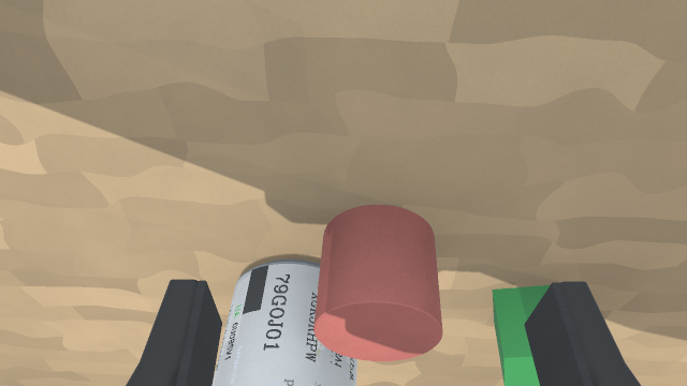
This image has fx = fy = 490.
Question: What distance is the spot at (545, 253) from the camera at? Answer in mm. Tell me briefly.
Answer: It's roughly 184 mm from the lens.

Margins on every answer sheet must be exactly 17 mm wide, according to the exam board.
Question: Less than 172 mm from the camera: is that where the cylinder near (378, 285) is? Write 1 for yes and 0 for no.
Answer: 1

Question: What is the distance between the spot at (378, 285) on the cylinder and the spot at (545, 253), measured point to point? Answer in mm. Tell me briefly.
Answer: Close to 76 mm.

